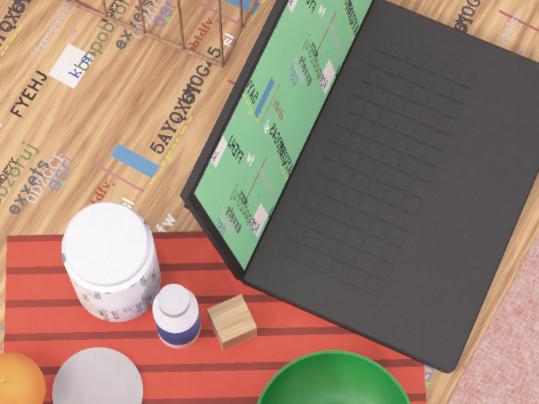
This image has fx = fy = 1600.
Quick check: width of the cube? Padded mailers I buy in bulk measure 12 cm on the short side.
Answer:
I'd put it at 4 cm.
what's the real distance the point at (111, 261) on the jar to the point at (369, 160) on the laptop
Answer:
32 cm
